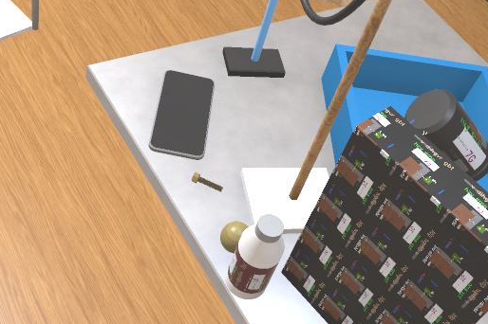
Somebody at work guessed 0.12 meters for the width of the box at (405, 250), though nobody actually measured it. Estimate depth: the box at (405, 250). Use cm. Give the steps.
True size ≈ 20.0 cm
Edge pixels: (328, 178), (474, 323)
Apparent size = √((474 − 328)² + (323 − 178)²) = 206 px
Focal length ≈ 700 px
Depth = focal length × true size ÷ apparent size = 700 × 20.0 ÷ 206 = 68.0 cm
